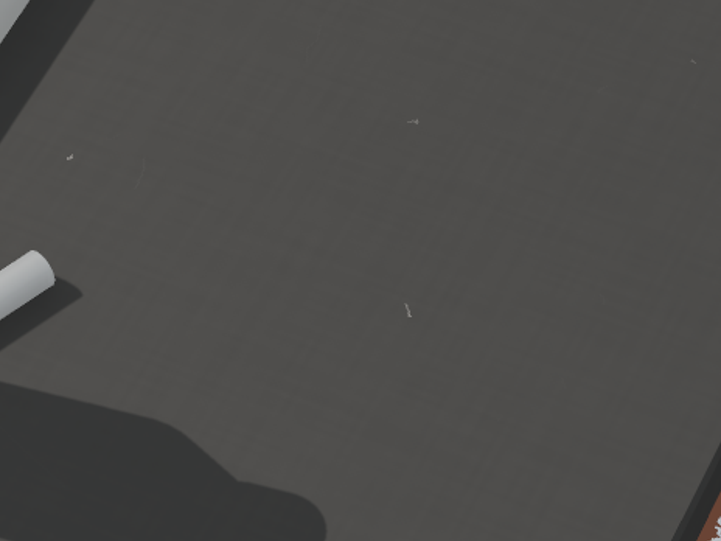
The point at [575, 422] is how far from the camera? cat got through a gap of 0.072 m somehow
1.23 m

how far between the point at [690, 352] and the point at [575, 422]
0.05 m

